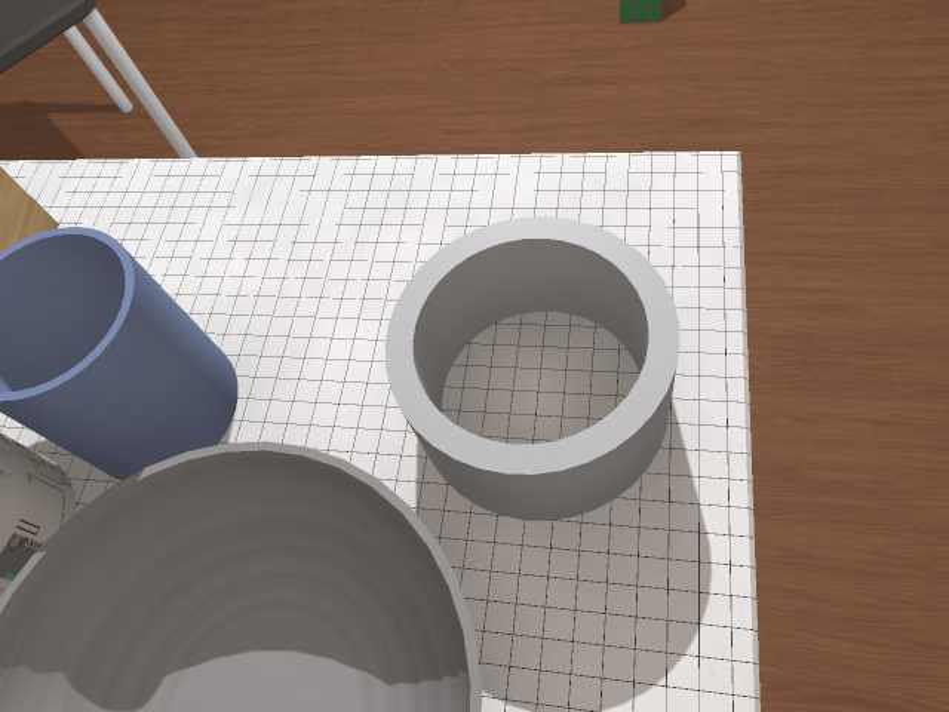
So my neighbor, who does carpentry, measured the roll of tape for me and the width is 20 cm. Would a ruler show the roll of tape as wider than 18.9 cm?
Yes.
